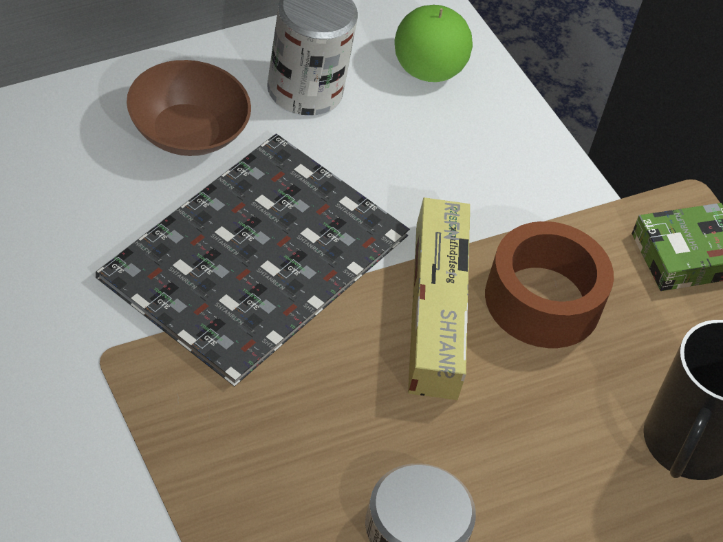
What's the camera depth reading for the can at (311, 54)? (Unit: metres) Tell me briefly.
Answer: The camera is 1.7 m from the can at (311, 54).
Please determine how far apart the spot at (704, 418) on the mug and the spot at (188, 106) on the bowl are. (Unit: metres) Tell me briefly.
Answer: Around 0.6 m.
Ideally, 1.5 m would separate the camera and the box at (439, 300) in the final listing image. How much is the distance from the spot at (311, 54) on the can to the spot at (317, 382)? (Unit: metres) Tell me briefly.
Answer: My estimate is 0.3 m.
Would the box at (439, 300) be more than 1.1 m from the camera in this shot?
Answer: Yep.
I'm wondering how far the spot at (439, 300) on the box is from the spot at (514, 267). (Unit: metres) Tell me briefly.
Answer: roughly 0.1 m
